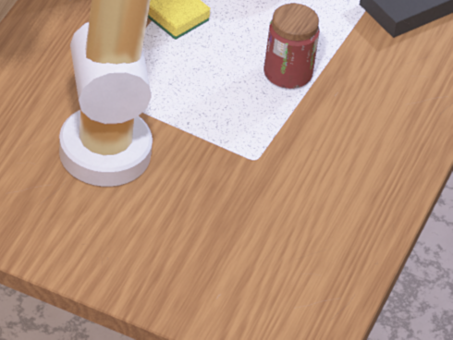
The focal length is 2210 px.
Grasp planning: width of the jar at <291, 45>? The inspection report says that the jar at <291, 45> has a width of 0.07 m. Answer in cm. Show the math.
Physical size ≈ 7.0 cm (given)
There's nothing to calculate: the width is 7.0 cm.
